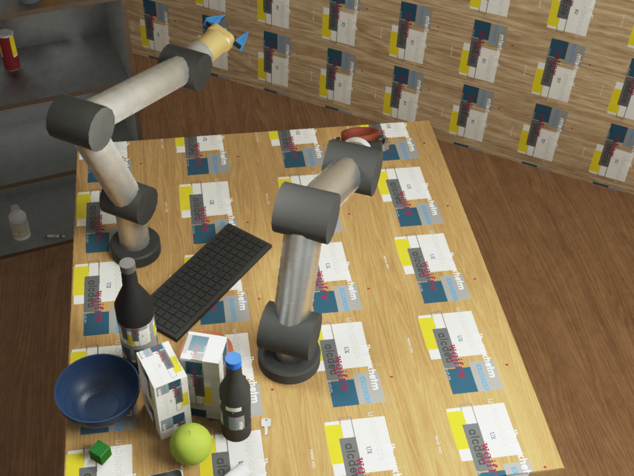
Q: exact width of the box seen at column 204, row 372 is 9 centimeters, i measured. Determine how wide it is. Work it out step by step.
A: Actual span ≈ 9.0 cm (given)
There's nothing to calculate: the width is 9.0 cm.
